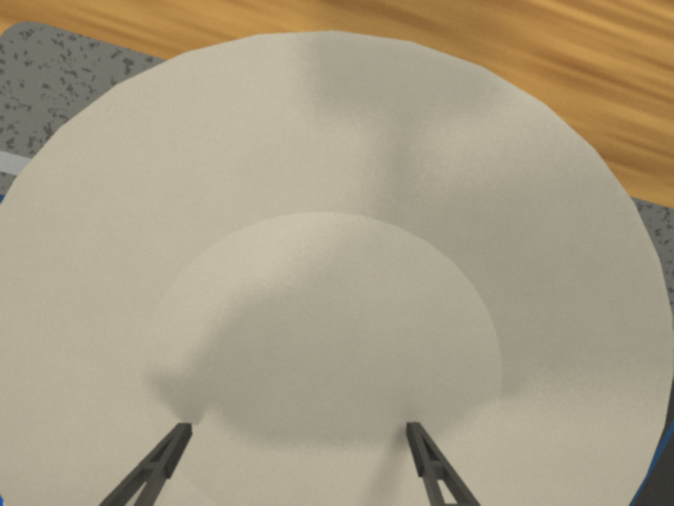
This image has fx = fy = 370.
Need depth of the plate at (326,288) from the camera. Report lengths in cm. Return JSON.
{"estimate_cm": 13.7}

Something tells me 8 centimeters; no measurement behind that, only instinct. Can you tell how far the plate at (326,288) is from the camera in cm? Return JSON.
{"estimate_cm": 13.7}

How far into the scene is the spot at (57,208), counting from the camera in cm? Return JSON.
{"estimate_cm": 11.6}

